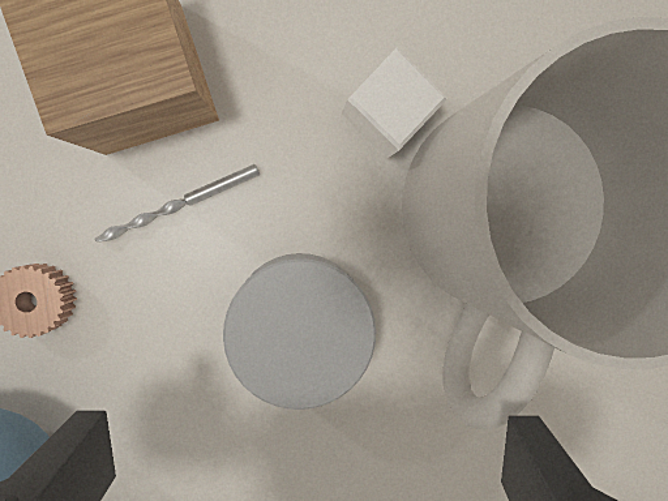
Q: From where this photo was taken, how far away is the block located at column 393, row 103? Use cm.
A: about 18.3 cm
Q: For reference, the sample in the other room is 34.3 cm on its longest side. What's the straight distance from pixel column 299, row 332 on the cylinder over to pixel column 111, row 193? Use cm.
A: about 9.8 cm
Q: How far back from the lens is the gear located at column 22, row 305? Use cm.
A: about 19.7 cm
